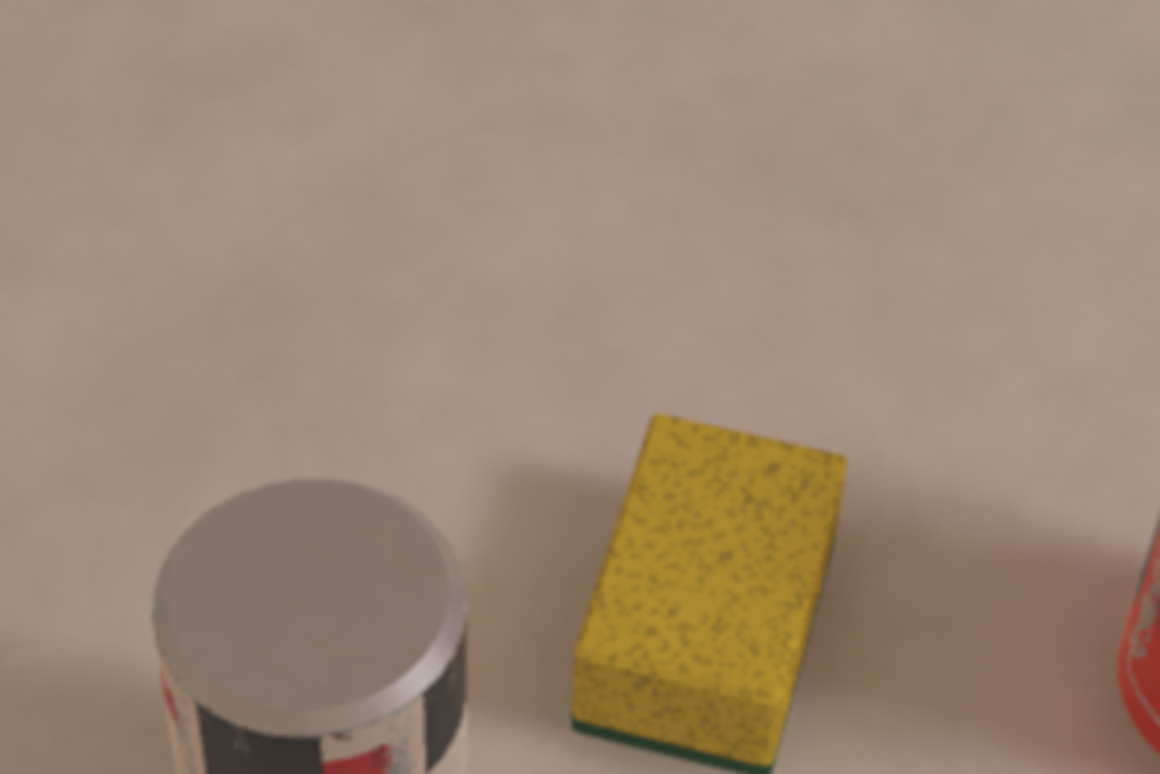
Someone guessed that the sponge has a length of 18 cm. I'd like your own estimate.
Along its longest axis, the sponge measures 9.3 cm.
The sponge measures 5.7 cm across.
